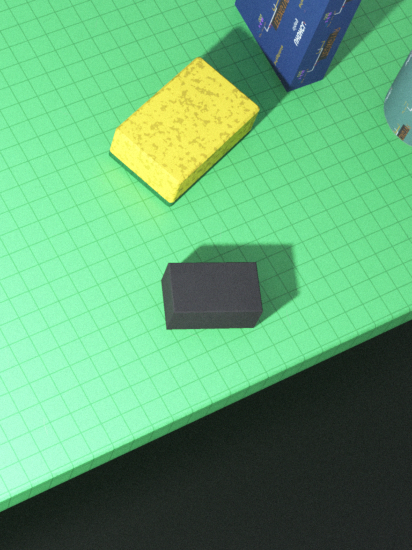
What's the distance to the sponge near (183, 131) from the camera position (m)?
1.26
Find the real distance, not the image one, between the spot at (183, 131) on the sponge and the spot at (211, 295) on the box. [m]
0.14
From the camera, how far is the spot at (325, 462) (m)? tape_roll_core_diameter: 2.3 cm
1.94
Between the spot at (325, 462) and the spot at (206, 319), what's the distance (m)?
0.76
